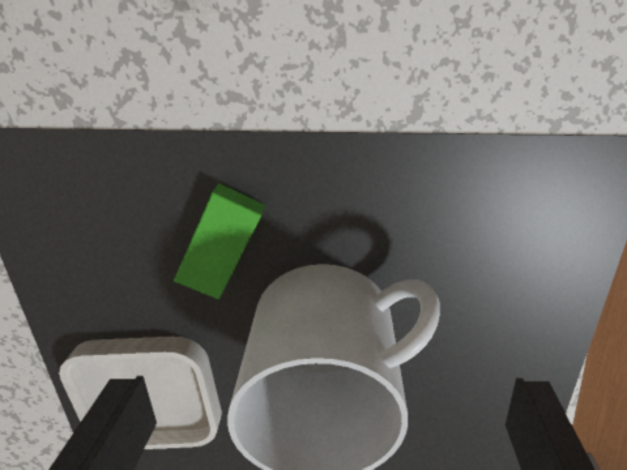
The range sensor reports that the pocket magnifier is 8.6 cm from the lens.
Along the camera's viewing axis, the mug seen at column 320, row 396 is 29.3 cm out.
